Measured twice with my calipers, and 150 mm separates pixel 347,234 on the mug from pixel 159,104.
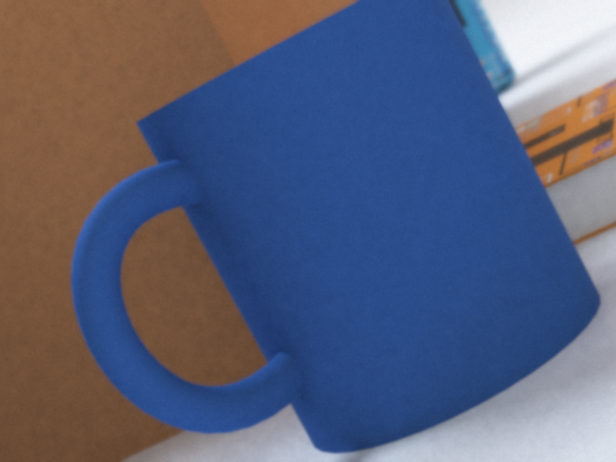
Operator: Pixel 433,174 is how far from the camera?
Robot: The camera is 349 mm from pixel 433,174.
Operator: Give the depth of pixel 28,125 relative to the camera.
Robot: The depth is 486 mm.
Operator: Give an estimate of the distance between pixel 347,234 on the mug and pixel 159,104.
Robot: Straight line: 150 mm.
